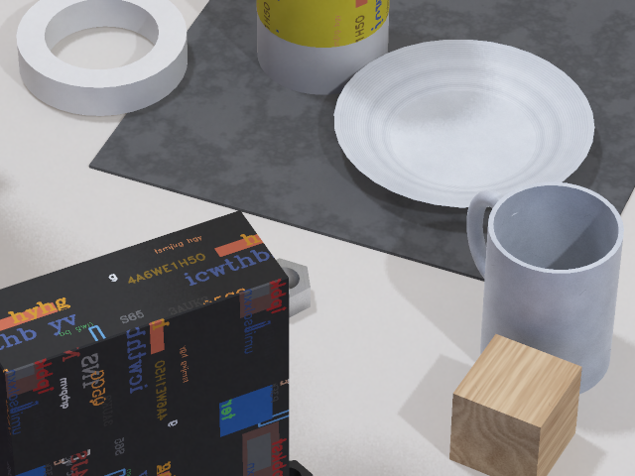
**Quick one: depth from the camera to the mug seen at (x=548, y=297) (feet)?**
5.2 feet

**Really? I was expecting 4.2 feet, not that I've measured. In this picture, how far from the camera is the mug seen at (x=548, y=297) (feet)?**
5.2 feet

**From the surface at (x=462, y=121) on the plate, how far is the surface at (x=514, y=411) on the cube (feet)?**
1 foot

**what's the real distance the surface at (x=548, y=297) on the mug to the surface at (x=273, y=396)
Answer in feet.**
0.6 feet

